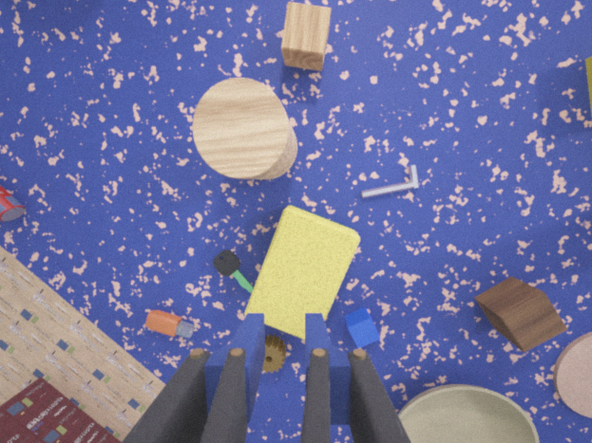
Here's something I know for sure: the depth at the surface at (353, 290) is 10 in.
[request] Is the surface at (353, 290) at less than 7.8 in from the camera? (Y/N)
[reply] N
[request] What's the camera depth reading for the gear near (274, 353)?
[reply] About 9.8 in
